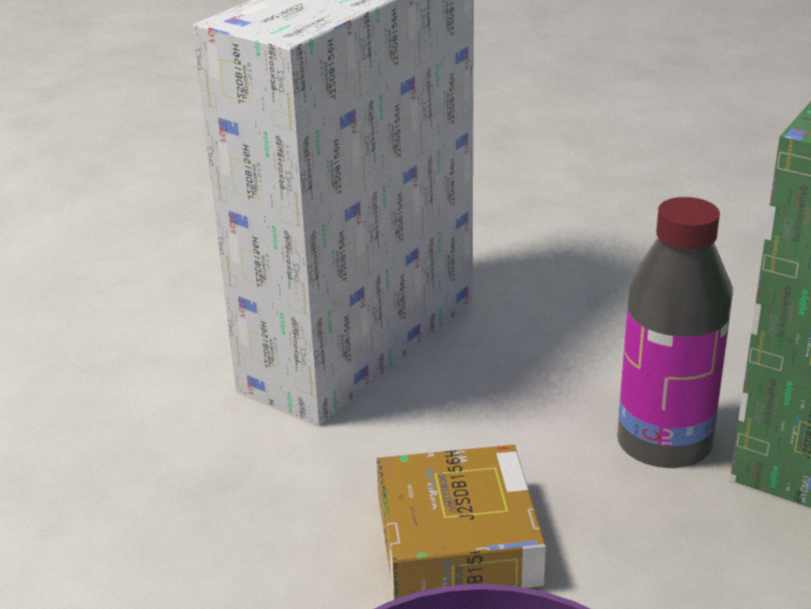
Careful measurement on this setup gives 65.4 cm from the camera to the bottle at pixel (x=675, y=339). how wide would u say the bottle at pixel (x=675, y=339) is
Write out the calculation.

Depth ~ 65.4 cm (from the question)
Endpoints: (625, 327), (726, 336)
Span in the image = sqrt((726 - 625)**2 + (336 - 327)**2) = 101 px
Focal length ~ 1290 px
True span = depth * span in the image / focal length = 65.4 * 101 / 1290 = 5.1 cm
